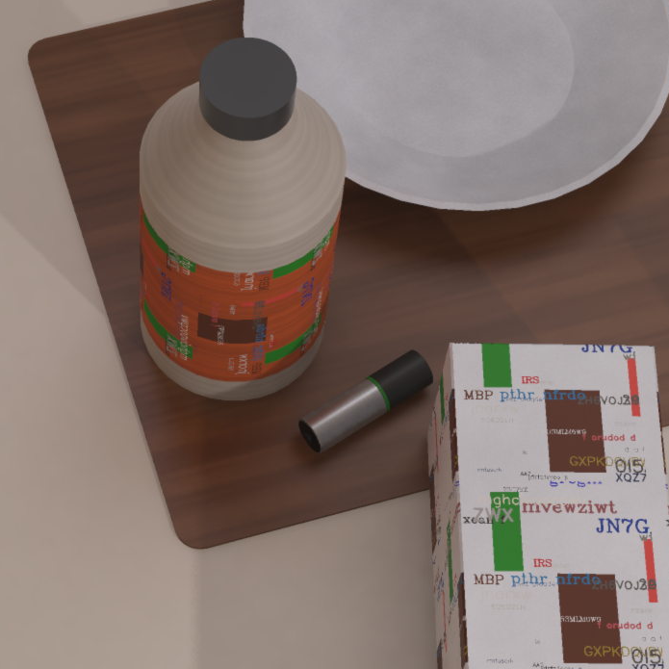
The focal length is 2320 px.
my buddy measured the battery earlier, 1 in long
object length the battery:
1 in.
